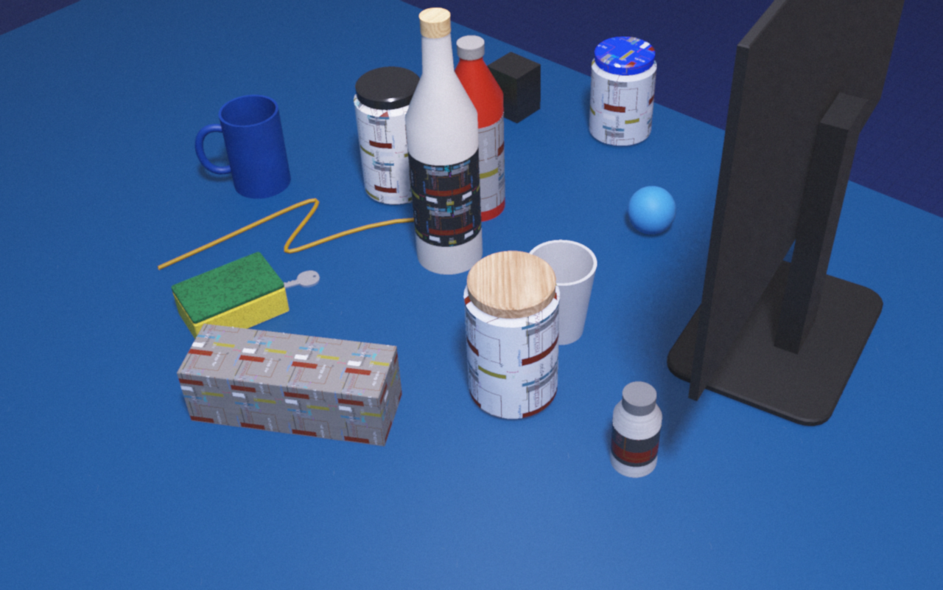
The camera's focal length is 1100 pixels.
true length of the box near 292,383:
21.4 centimeters
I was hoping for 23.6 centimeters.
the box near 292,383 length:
21.4 centimeters
